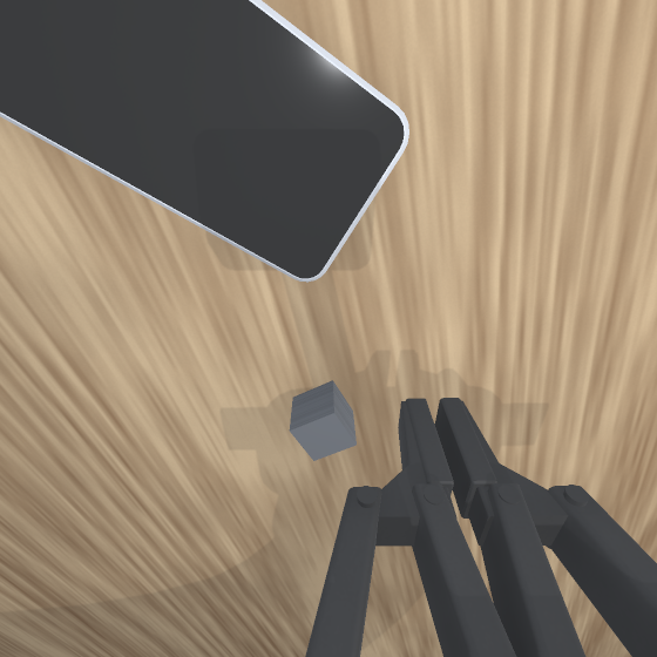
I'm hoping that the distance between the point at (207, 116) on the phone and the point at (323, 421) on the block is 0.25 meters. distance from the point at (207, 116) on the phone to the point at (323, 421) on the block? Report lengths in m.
0.12 meters

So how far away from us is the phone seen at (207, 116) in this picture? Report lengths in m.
0.11 meters

